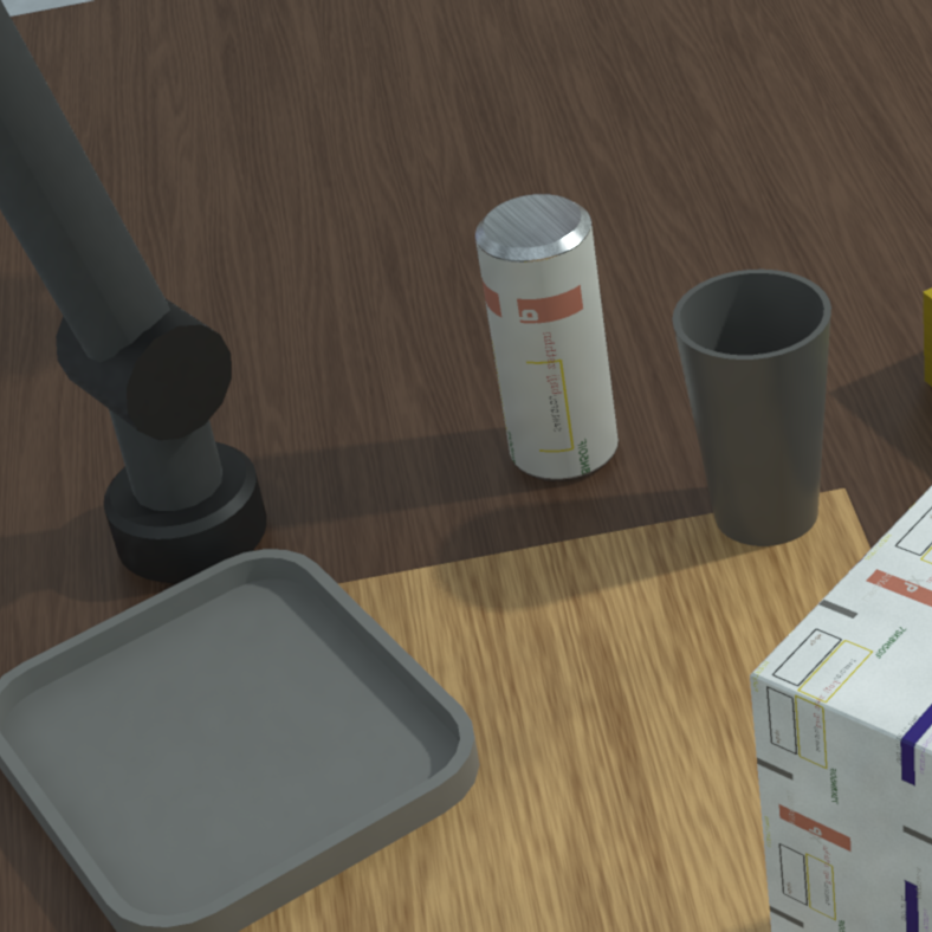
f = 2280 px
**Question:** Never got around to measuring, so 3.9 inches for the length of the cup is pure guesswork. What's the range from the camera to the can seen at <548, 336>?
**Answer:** 41 inches.

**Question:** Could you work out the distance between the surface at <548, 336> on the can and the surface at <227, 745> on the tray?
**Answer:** 9.3 inches.

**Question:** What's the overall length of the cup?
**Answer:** 4.9 inches.

